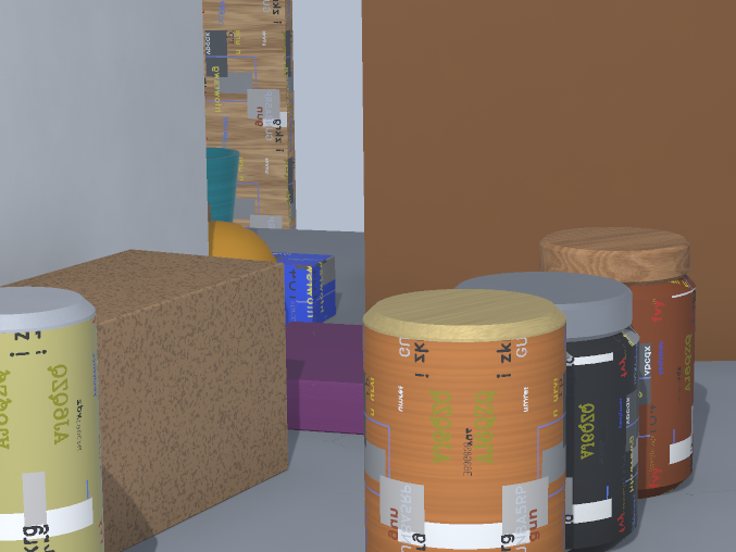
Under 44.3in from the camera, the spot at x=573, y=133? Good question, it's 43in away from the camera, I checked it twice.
Yes
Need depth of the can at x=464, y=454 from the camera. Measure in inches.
Approximately 28.2in
